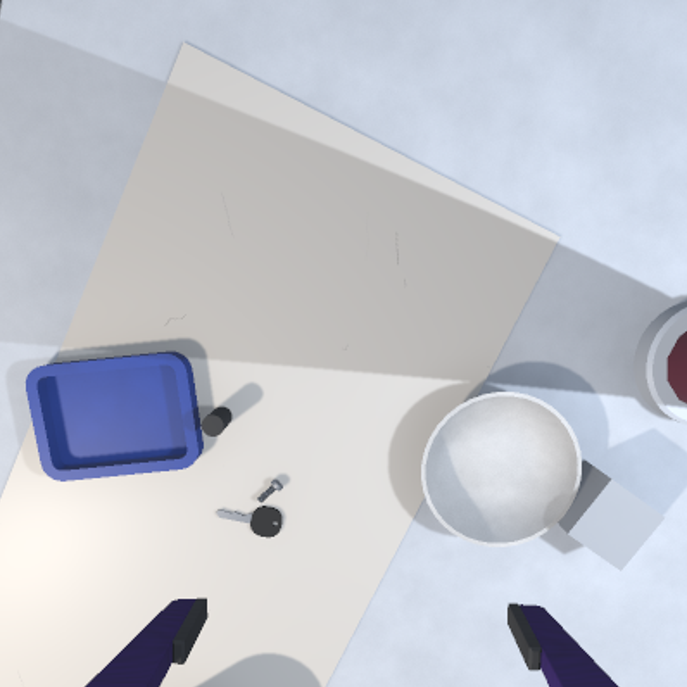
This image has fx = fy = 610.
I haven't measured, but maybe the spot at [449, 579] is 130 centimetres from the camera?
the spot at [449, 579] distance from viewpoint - 45 centimetres.
